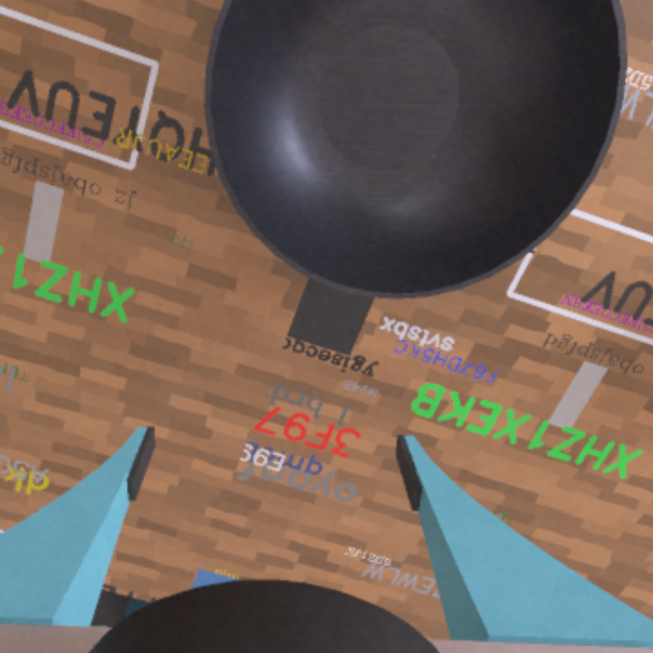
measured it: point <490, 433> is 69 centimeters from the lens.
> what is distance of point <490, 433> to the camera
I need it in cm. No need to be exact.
69 centimeters.
